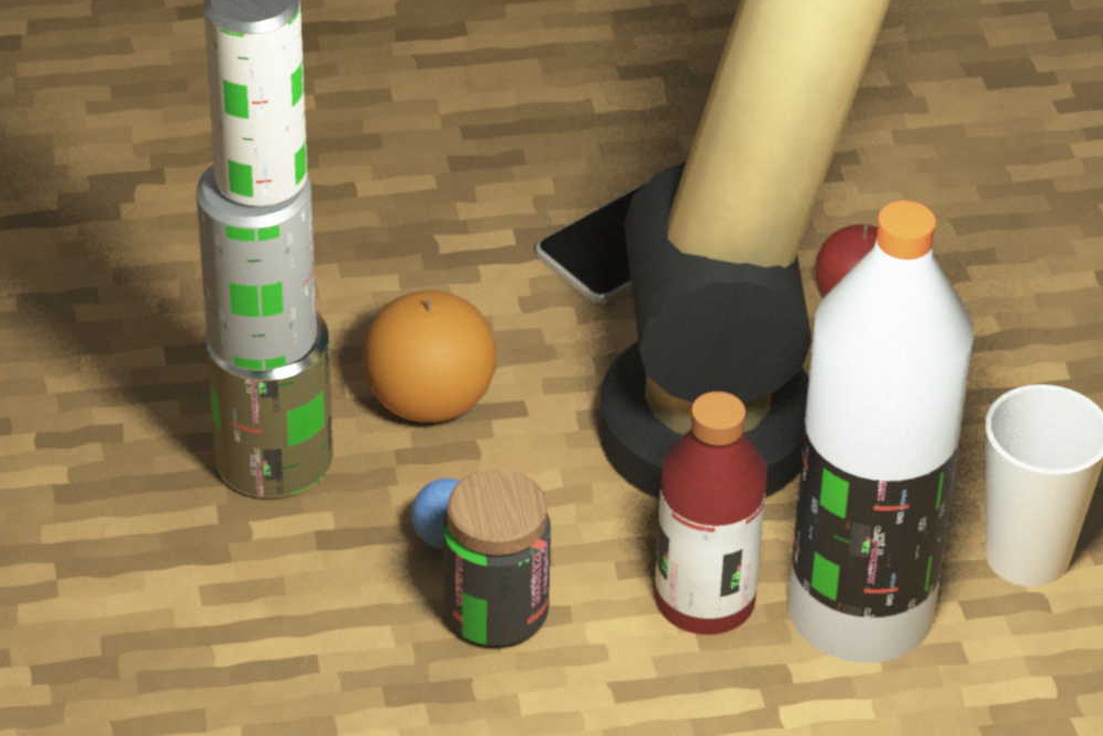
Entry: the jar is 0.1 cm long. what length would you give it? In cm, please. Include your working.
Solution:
0.1 cm can't be right, so I'll go by the picture.
Distance from the camera ≈ 199.3 cm
Opposite edges: (497, 470), (497, 645)
Size in the image = 645 - 470 = 175 px
Focal length ≈ 3400 px
True size = distance from the camera * size in the image / focal length = 199.3 * 175 / 3400 = 10.3 cm
